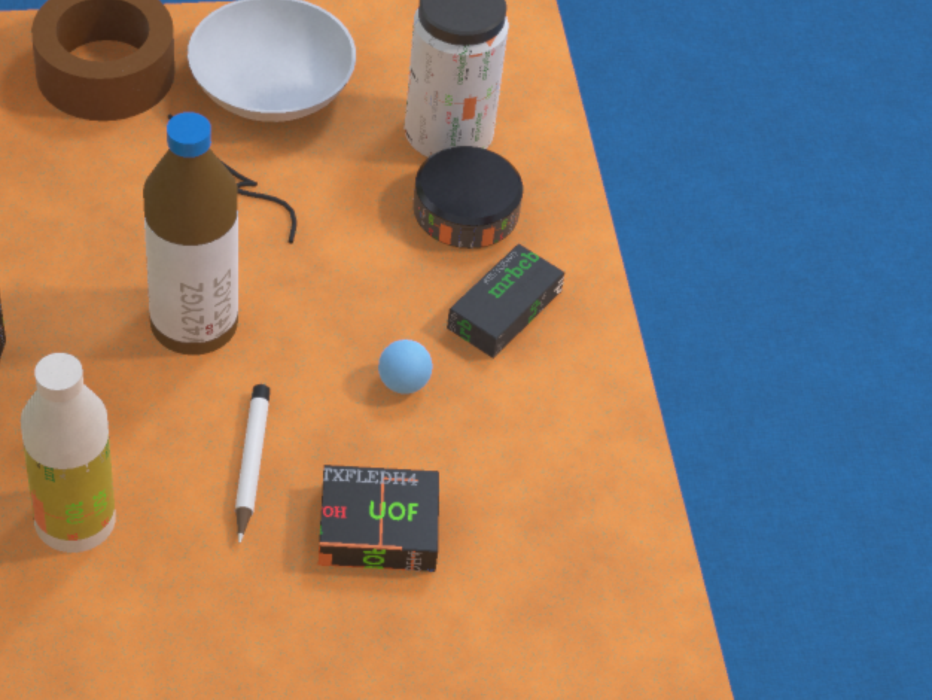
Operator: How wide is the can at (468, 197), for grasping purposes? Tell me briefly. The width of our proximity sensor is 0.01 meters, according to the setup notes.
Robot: Looks like 0.08 meters.
